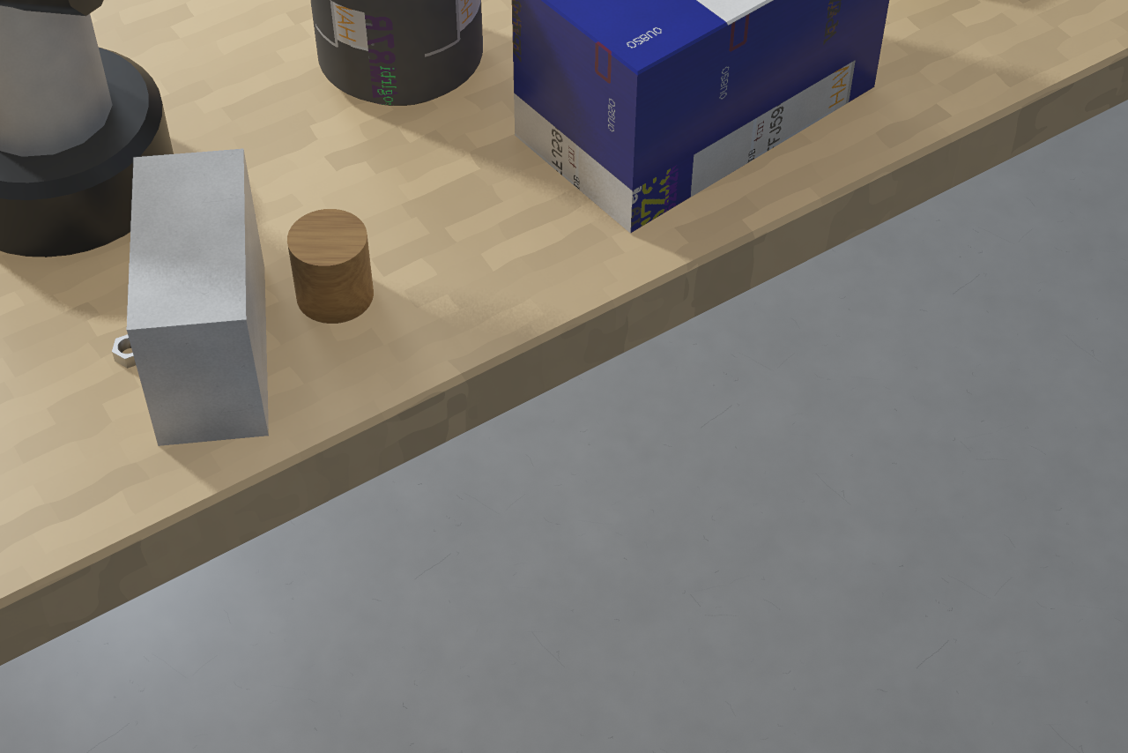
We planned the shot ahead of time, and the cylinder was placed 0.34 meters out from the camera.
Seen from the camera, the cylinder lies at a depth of 0.34 meters.
